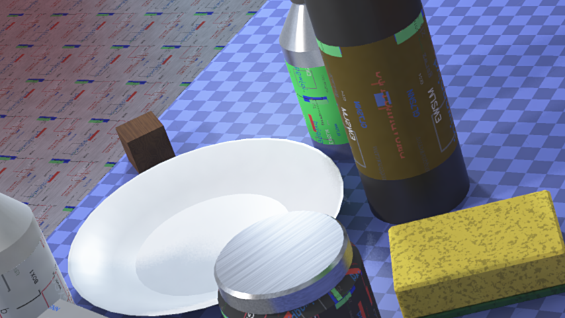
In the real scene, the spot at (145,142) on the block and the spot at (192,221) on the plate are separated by 109 millimetres, point to point.
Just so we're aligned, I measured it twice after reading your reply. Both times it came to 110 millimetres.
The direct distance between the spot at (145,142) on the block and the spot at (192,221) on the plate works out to 110 millimetres.
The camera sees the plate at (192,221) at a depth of 1133 millimetres.
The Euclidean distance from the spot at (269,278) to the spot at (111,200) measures 345 millimetres.
